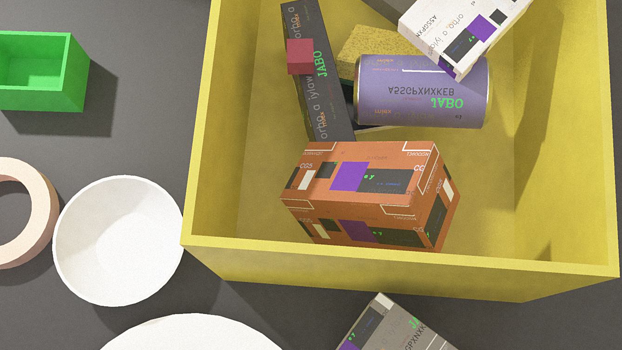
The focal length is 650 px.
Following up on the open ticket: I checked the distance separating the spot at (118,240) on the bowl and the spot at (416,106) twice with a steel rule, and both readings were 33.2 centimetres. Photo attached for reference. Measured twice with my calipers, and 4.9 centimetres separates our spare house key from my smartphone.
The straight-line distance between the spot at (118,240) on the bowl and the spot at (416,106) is 33.2 centimetres.
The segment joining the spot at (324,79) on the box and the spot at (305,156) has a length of 9.2 centimetres.
